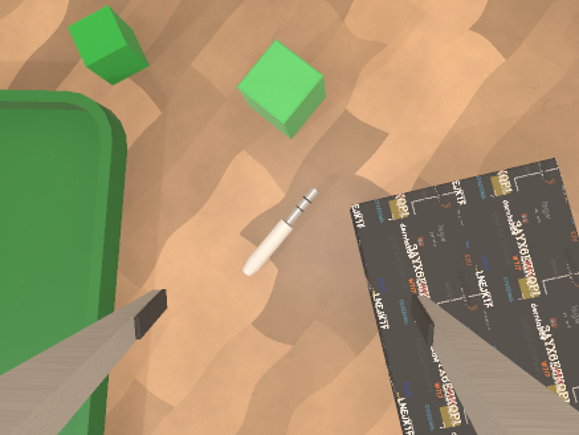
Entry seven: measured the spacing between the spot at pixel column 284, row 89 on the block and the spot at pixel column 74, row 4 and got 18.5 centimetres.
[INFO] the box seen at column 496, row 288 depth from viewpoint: 20.8 centimetres.
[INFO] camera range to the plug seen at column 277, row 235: 25.7 centimetres.
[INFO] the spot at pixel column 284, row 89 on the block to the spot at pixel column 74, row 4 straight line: 18.5 centimetres.
